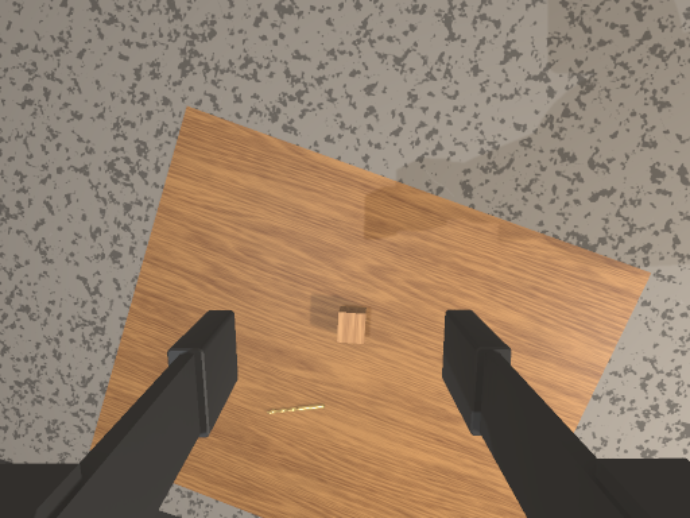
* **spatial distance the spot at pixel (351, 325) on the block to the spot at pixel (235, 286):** 117 mm
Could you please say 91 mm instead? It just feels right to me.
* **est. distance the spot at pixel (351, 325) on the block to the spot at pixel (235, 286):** 117 mm
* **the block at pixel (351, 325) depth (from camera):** 350 mm
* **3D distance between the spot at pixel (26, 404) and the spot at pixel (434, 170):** 471 mm
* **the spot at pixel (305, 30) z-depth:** 342 mm
